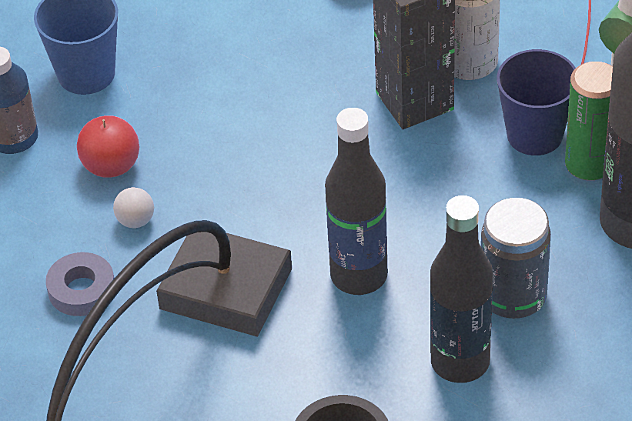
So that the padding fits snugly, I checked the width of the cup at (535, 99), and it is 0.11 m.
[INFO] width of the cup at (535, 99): 0.11 m
